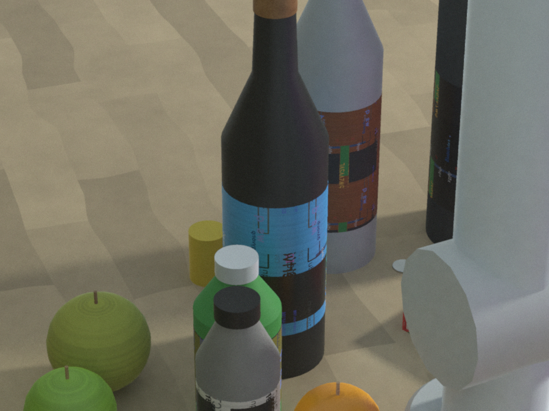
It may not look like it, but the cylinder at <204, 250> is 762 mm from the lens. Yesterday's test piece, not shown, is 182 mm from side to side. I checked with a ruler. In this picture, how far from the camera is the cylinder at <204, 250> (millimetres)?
762 mm
